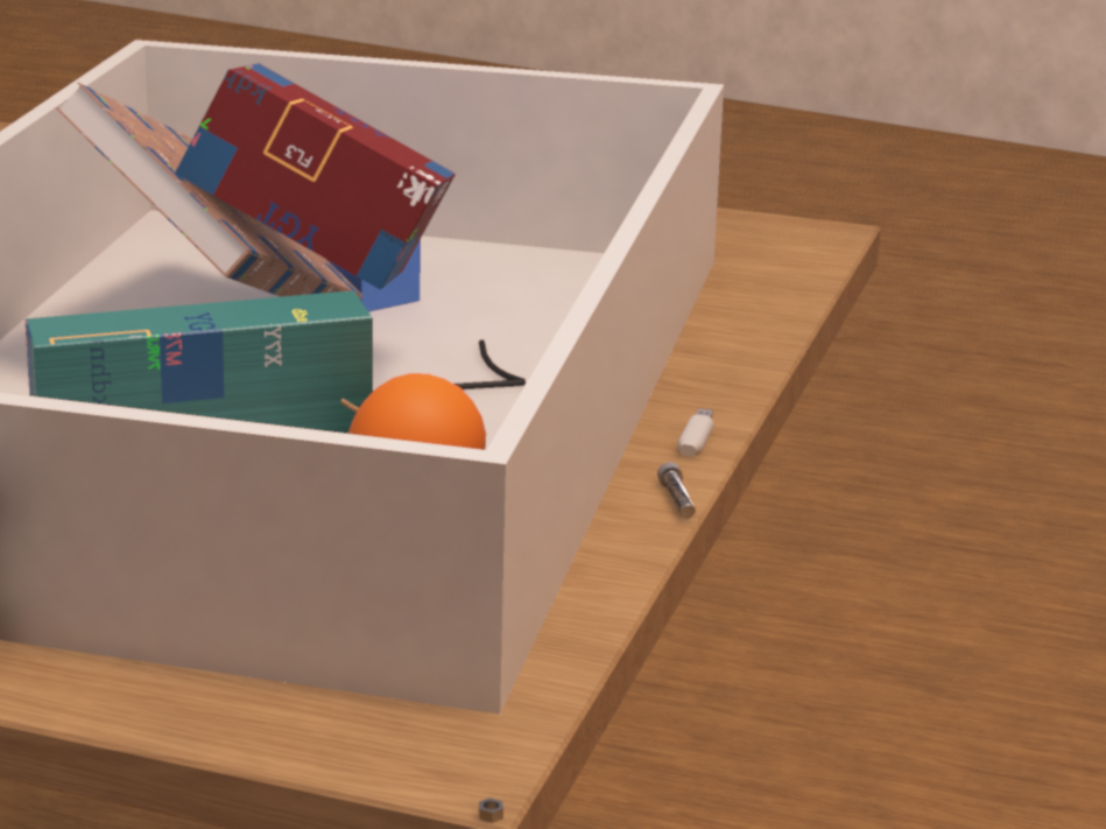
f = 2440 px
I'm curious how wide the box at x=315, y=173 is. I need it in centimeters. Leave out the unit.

7.9

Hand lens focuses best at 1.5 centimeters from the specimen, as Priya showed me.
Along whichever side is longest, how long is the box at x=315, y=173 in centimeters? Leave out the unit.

13.4

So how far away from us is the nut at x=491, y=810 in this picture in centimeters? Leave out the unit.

98.7

